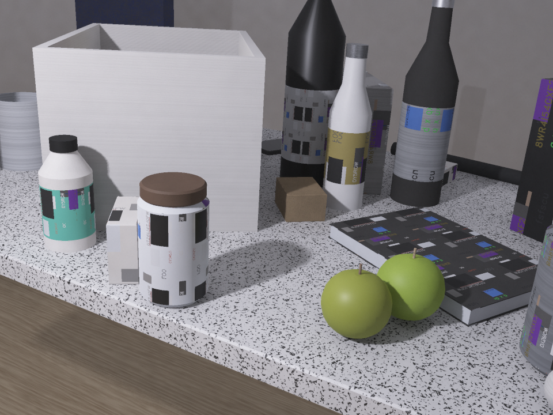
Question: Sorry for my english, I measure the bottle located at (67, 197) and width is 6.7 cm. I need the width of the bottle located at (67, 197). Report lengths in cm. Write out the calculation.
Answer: True span = 6.7 cm (given)
Answer: 6.7 cm
